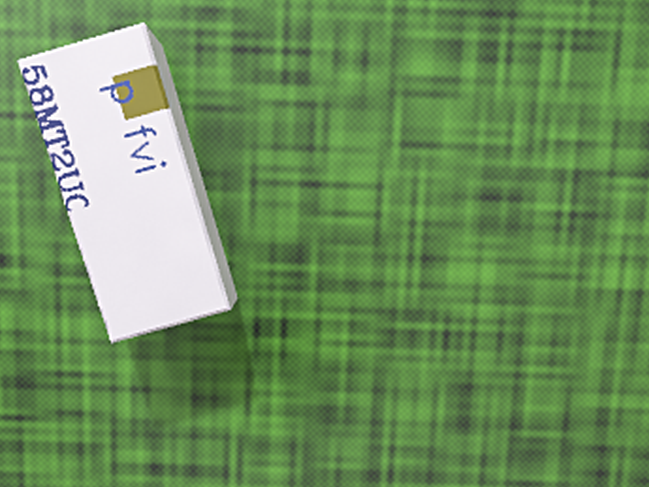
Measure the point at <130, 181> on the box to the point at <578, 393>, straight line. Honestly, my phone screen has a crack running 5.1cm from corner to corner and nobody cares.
I get 13cm.
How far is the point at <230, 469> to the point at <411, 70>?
They're about 11.7cm apart.
